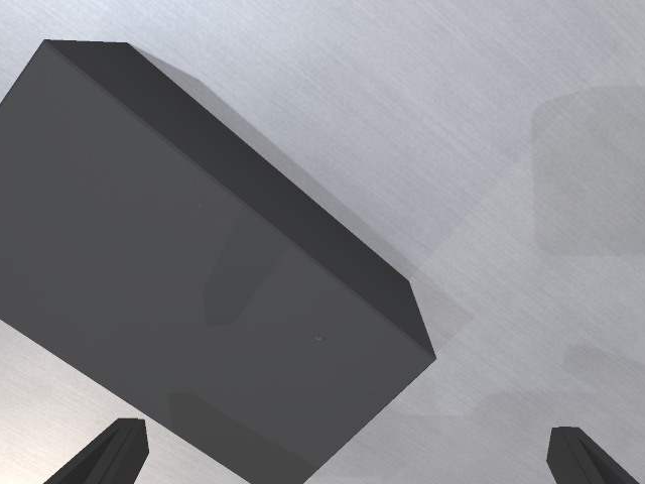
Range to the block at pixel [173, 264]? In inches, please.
4in
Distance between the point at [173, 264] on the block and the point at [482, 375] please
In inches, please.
3.8in
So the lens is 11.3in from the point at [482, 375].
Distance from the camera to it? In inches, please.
11.3in
